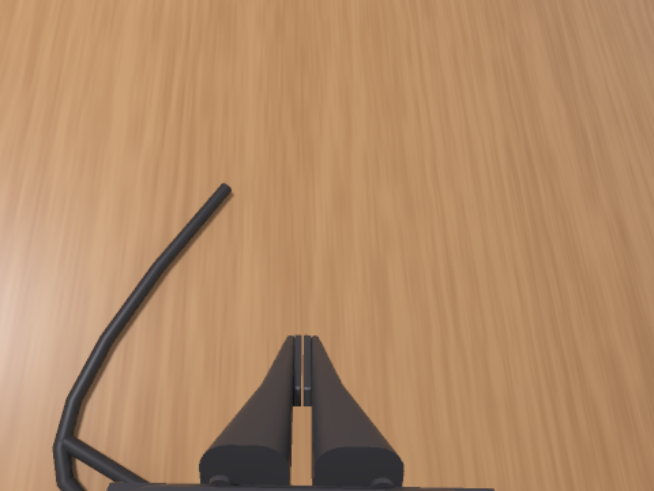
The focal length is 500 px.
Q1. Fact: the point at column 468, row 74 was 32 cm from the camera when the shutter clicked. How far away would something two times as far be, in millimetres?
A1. 640 millimeters

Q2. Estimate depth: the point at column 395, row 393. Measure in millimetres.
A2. 228 millimeters

